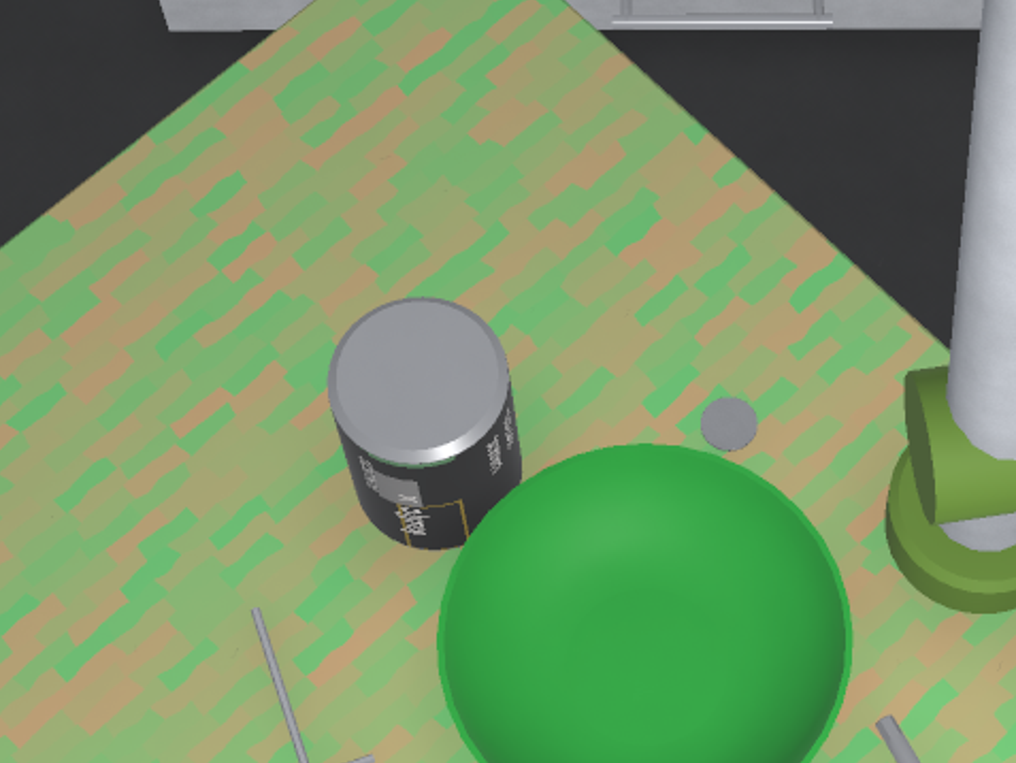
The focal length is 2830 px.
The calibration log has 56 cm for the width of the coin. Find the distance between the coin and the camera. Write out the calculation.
56 cm can't be right, so I'll go by the picture.
True span ≈ 2.4 cm
Opposite edges: (709, 404), (746, 442)
Span in the image = √((746 − 709)² + (442 − 404)²) = 53 px
Depth = focal length × true span / span in the image = 2830 × 2.4 / 53 = 128.2 cm
